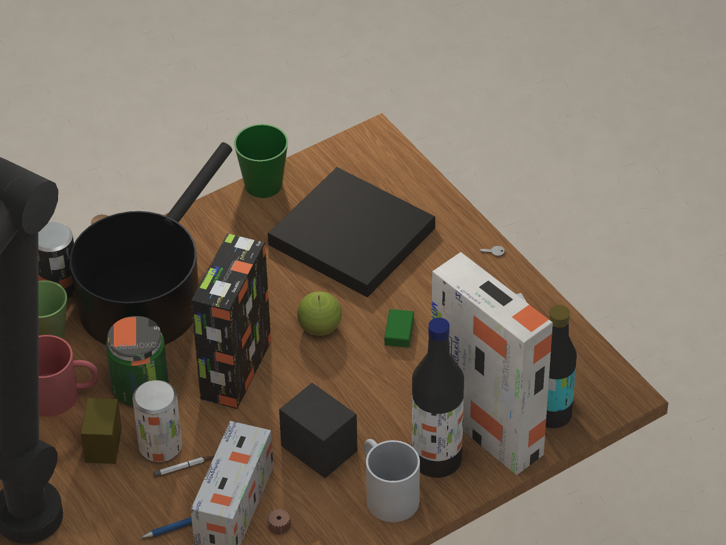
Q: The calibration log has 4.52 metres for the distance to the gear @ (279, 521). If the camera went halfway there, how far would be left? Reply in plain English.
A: Going by the figure you gave, it's 2.26 metres.
